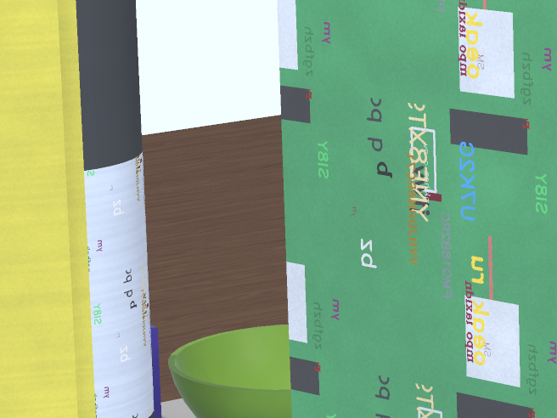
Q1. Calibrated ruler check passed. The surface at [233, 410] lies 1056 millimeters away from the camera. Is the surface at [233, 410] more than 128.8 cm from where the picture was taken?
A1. no

